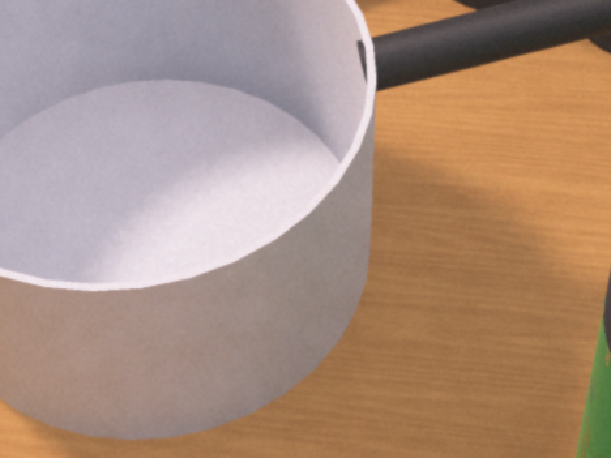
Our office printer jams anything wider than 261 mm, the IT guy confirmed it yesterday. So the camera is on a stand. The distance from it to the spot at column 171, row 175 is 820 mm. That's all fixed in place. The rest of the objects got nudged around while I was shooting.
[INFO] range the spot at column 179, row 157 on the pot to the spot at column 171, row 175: 11 mm
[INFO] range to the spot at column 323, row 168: 819 mm
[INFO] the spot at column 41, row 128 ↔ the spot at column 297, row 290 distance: 198 mm
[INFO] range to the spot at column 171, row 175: 820 mm
